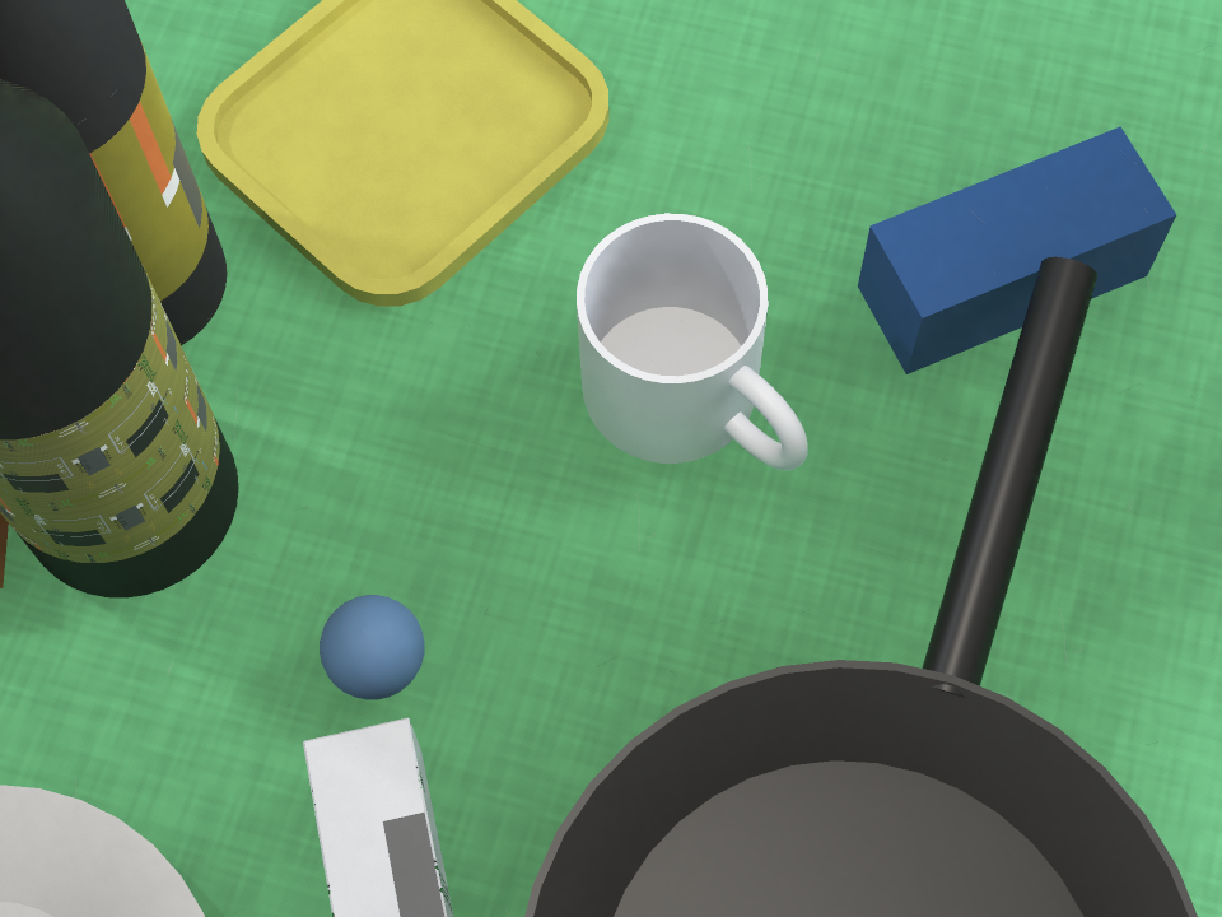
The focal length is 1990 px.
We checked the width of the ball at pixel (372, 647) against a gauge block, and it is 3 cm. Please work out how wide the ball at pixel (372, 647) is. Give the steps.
Physical span = 3.0 cm (from the question)
So the width is 3.0 cm.
